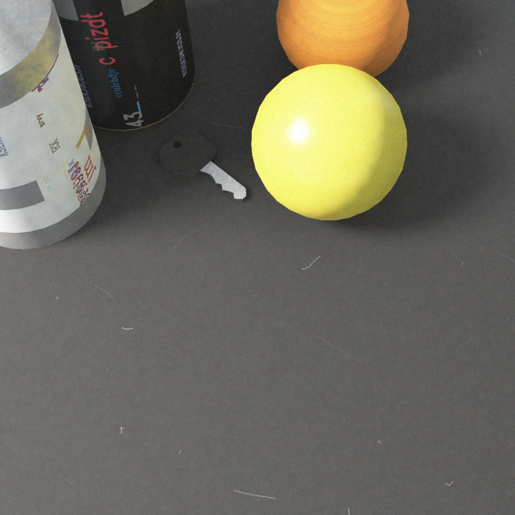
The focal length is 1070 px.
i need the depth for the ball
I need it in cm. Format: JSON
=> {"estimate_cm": 42.7}
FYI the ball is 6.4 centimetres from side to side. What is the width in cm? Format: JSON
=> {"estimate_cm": 6.4}
